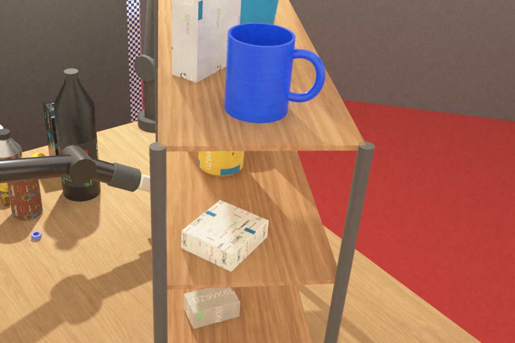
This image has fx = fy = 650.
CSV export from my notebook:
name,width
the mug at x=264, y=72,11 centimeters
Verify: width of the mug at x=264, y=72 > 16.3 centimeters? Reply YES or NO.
NO
